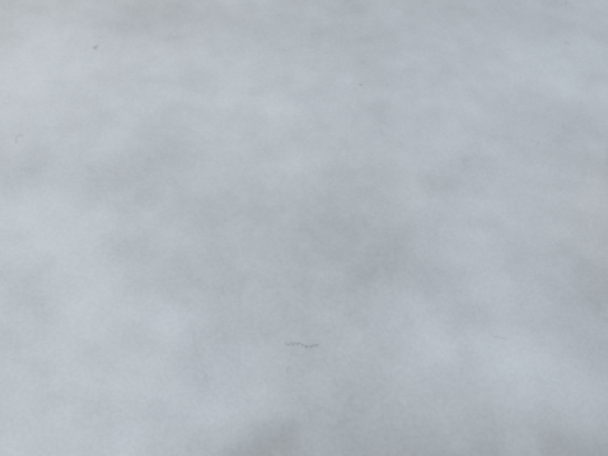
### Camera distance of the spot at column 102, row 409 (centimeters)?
19.2

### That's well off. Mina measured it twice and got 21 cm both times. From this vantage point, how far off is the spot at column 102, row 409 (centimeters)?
21

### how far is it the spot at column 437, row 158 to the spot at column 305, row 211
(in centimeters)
6.1

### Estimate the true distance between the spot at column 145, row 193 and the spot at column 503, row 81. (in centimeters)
16.6

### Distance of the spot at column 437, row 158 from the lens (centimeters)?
28.5

